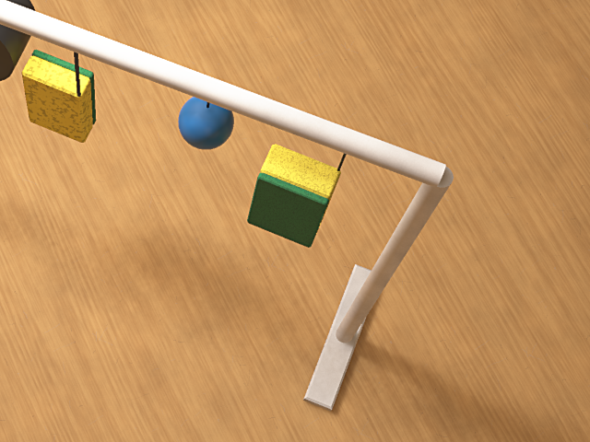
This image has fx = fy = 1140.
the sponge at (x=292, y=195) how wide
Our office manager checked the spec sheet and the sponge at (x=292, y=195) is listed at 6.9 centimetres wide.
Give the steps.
Physical size ≈ 6.9 cm (given)
Answer: 6.9 cm
